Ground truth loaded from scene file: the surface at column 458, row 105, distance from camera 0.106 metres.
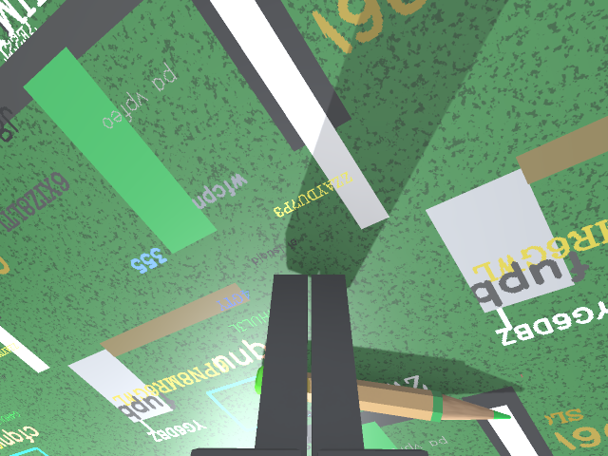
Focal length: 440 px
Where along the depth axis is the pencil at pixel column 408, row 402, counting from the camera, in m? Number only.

0.154

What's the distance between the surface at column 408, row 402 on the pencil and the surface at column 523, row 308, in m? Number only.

0.051

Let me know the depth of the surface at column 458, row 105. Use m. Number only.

0.106

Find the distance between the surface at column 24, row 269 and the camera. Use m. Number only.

0.163

